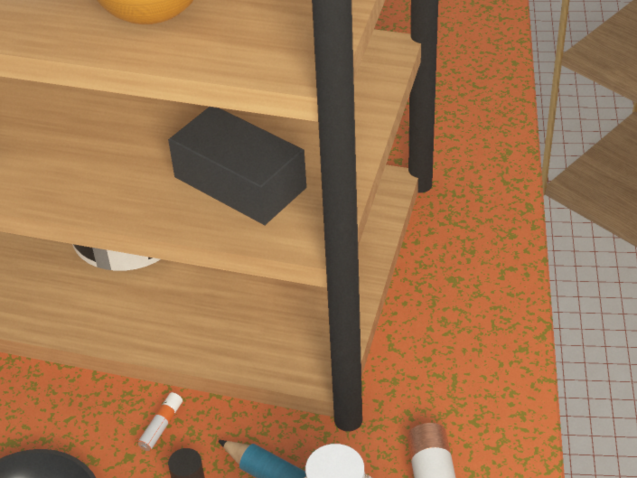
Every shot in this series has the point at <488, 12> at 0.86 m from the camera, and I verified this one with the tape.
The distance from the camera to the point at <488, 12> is 0.86 m.
